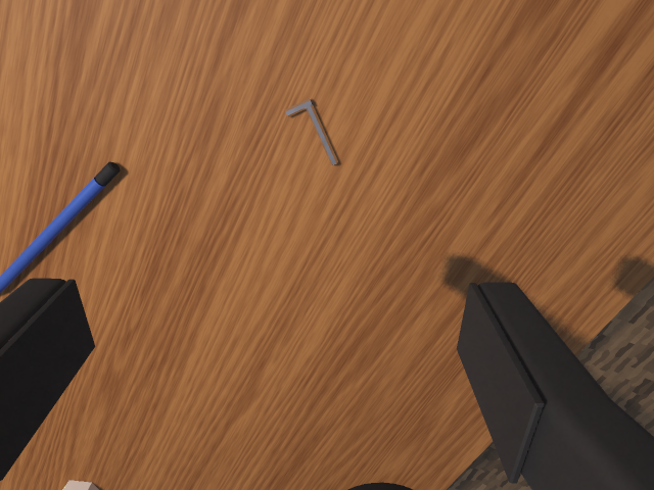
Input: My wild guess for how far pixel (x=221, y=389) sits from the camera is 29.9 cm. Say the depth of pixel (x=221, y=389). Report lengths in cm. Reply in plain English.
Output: That's 31.1 cm.
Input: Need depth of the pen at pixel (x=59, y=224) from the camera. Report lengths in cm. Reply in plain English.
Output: The depth is 25.1 cm.
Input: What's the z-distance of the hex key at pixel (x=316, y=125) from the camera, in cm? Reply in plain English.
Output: Looks like 22.5 cm.
